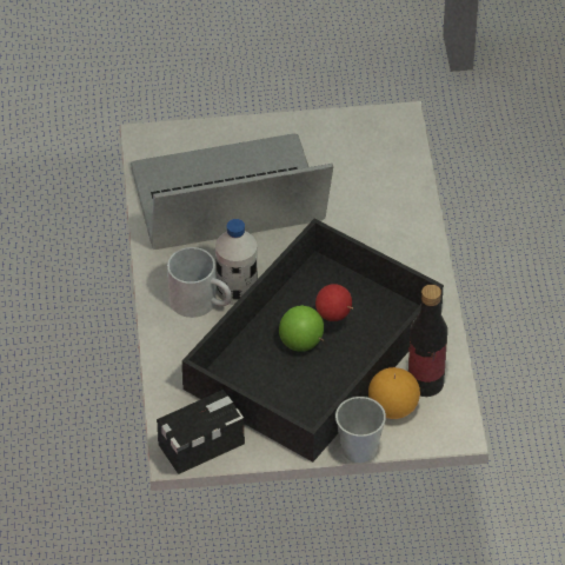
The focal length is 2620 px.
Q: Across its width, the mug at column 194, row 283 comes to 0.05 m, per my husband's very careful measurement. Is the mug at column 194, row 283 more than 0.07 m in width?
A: No.
